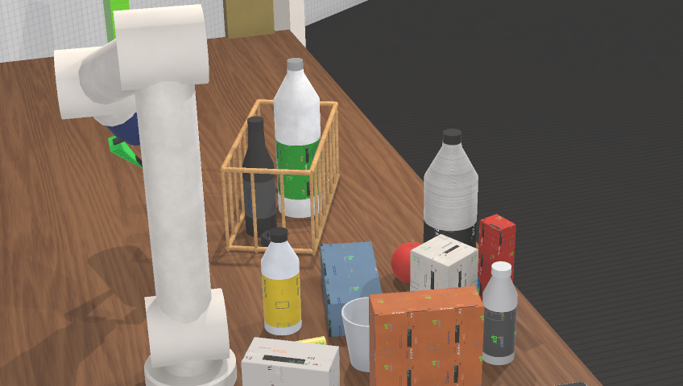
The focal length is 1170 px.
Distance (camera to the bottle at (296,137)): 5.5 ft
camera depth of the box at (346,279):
4.8 ft
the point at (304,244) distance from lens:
5.4 ft
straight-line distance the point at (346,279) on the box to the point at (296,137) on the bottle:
0.9 ft
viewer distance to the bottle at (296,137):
5.5 ft
